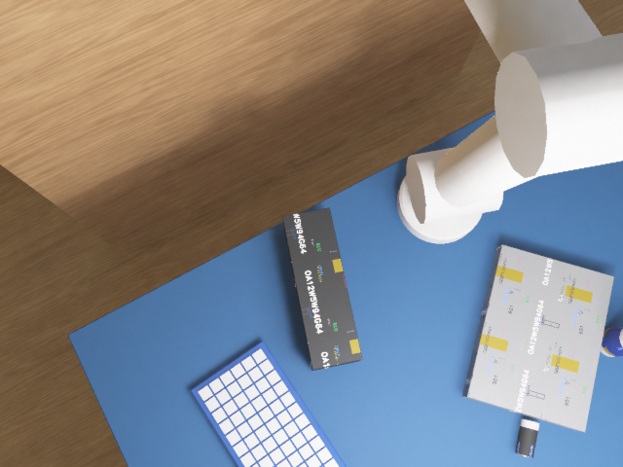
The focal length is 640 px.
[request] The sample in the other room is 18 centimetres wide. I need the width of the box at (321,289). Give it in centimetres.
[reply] Approx. 7.2 centimetres
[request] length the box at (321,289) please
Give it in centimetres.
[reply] Approx. 22.6 centimetres
